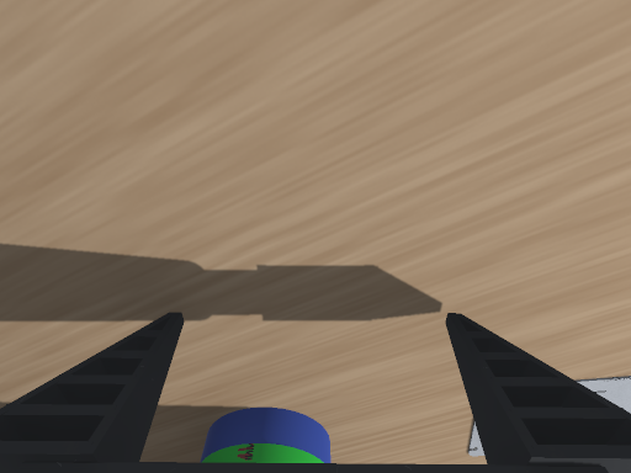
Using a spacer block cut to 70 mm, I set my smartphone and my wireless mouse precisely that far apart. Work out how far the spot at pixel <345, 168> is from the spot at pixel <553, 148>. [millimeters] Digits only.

53

